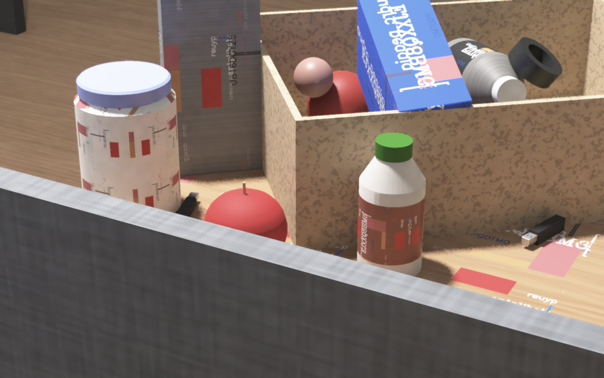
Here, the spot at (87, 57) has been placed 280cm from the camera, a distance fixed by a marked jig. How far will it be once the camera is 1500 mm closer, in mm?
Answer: 1300 mm
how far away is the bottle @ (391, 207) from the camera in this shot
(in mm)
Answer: 653 mm
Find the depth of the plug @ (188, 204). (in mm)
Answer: 750 mm
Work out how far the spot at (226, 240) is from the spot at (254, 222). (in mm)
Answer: 266 mm
